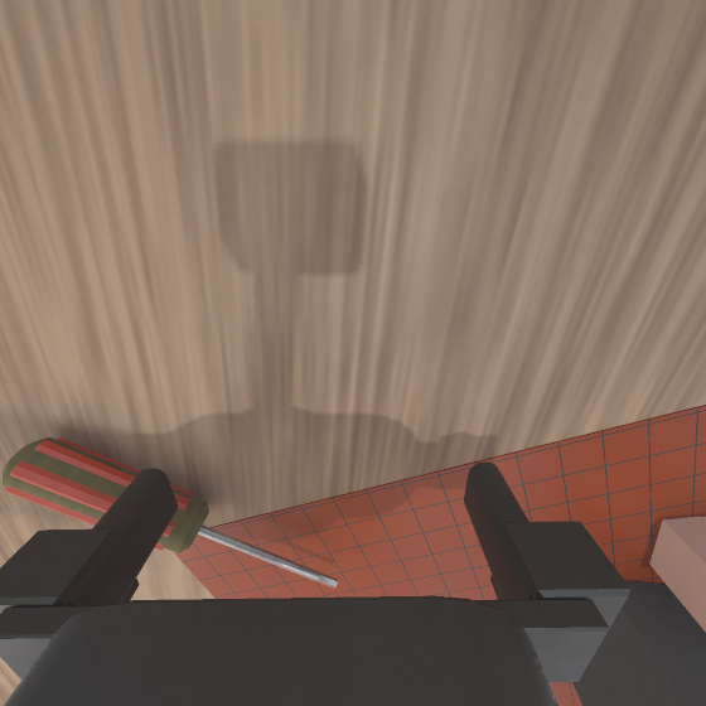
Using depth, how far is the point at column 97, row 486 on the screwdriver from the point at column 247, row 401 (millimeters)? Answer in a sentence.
The direct distance between the point at column 97, row 486 on the screwdriver and the point at column 247, row 401 works out to 70 mm.
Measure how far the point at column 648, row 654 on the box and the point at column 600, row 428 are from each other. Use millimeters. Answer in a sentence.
Going straight from the point at column 648, row 654 on the box to the point at column 600, row 428 covers 104 mm.
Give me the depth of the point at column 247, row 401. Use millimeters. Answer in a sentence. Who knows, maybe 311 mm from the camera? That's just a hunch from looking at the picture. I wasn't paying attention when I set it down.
The depth of the point at column 247, row 401 is 125 mm.
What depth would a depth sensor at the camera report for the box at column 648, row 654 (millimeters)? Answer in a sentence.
The distance between the lens and the box at column 648, row 654 is 130 mm.
